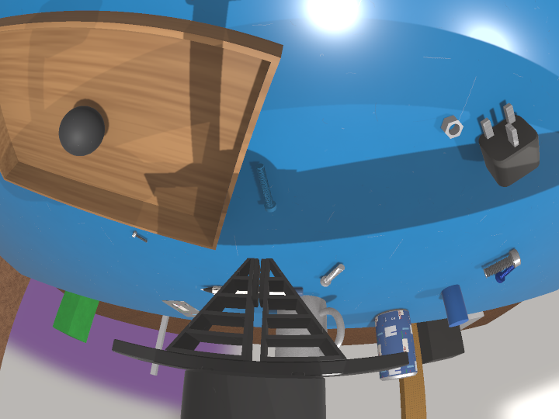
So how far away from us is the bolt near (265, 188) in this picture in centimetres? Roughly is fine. 18 centimetres
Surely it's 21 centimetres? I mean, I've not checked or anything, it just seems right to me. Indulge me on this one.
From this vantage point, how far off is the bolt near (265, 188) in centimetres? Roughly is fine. 18 centimetres
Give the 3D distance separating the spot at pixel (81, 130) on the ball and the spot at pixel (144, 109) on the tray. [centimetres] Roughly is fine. 4 centimetres
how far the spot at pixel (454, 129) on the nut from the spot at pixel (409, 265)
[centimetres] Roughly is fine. 19 centimetres
